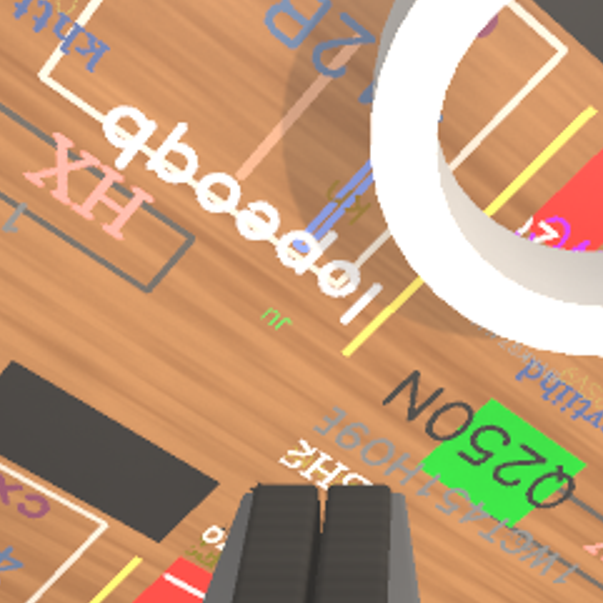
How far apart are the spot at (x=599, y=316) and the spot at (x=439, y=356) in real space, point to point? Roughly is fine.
2 inches
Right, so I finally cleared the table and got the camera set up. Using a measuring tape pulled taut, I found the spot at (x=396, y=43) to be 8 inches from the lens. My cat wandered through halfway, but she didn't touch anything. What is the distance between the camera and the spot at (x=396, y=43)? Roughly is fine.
8 inches
